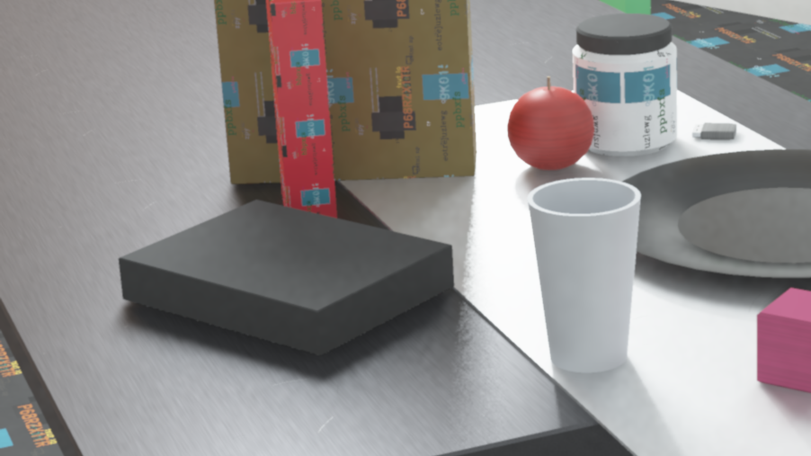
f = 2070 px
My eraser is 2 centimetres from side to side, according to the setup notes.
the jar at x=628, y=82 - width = 7.9 centimetres
